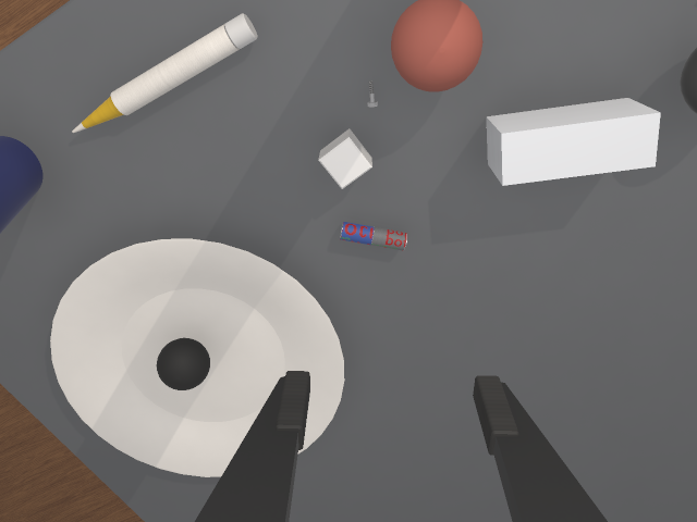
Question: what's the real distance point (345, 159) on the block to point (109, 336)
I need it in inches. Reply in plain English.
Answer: From point (345, 159) on the block to point (109, 336) it is 10.1 inches.

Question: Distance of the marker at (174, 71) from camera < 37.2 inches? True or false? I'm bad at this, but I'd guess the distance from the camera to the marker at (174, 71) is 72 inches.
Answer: true

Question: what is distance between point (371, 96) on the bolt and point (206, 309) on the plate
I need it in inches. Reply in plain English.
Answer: A straight line from point (371, 96) on the bolt to point (206, 309) on the plate would be 8.6 inches long.

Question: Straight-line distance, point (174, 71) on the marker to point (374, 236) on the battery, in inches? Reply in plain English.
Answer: Point (174, 71) on the marker and point (374, 236) on the battery are 7.1 inches apart.

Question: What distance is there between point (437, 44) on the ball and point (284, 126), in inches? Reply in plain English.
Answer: The 3D distance between point (437, 44) on the ball and point (284, 126) comes to 5.1 inches.

